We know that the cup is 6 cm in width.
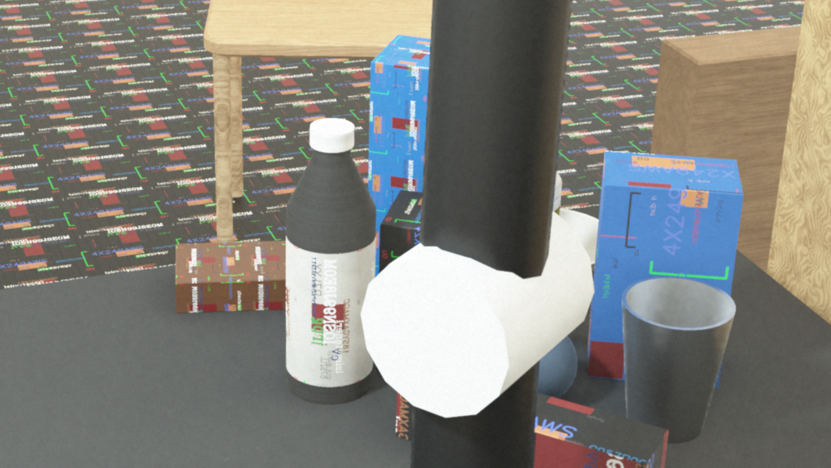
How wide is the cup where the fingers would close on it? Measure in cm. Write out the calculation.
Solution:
Real size = 6.0 cm (your figure)
Answer: 6.0 cm
